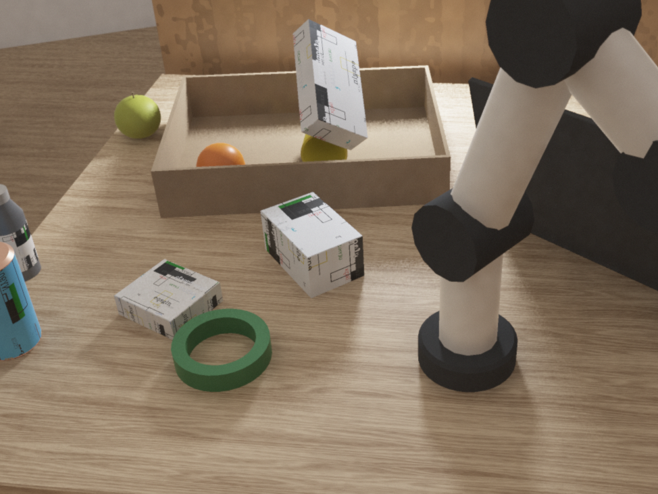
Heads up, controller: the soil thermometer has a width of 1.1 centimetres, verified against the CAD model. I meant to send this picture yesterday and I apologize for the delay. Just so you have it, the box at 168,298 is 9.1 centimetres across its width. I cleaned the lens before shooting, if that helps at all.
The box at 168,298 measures 9.1 centimetres across.
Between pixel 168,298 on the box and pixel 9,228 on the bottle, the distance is 21.7 centimetres.
